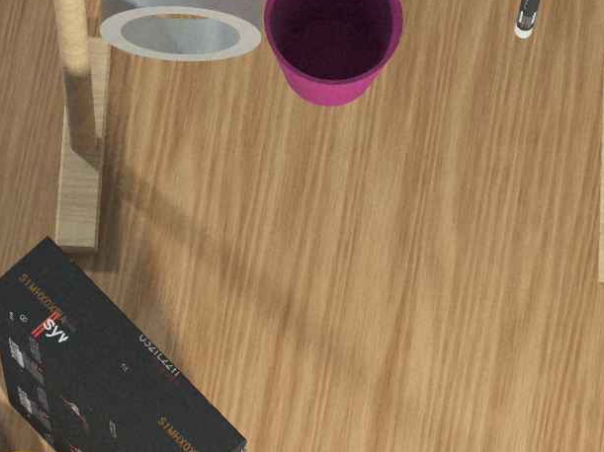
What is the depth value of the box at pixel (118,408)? 7.6 ft
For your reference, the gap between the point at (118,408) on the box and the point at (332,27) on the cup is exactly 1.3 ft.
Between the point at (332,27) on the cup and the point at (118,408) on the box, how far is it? 1.3 ft
